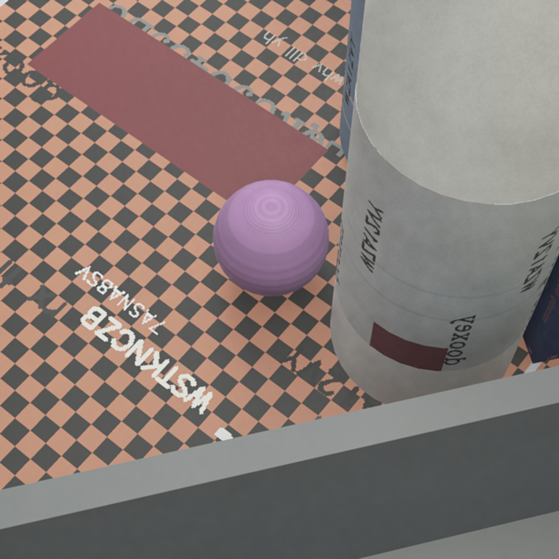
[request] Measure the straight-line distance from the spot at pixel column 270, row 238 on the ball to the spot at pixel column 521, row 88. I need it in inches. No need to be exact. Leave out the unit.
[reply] 7
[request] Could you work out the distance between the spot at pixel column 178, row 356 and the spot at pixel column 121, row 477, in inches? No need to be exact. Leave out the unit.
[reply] 6
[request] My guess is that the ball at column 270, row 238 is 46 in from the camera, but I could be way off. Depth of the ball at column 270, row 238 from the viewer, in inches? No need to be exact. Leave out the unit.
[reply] 17
